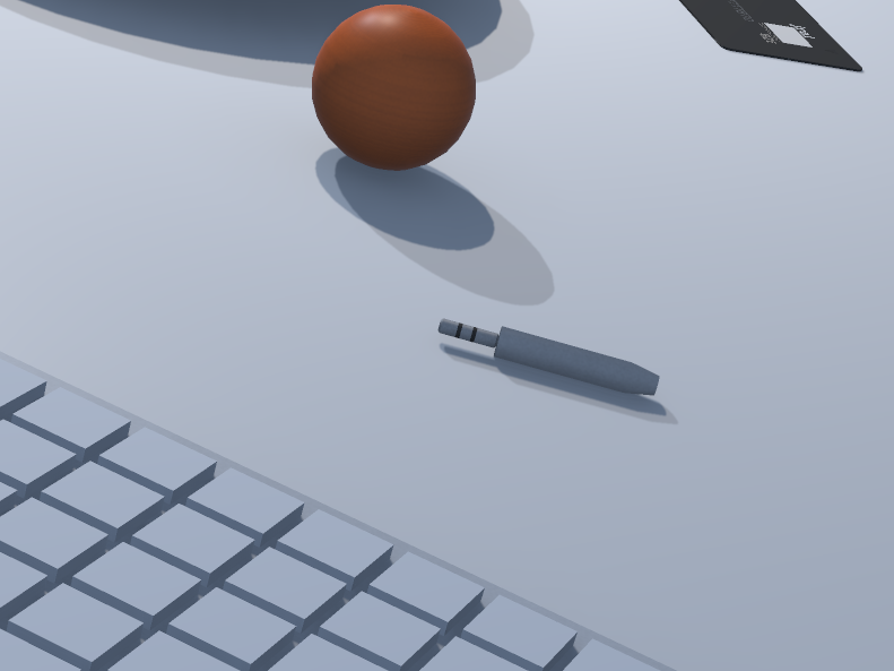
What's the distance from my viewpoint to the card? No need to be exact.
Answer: approx. 88 centimeters
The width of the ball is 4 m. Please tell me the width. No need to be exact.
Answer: Roughly 4 centimeters. The 4 m figure must have the wrong number or unit.
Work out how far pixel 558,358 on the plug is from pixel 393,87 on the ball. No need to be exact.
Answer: approx. 10 centimeters
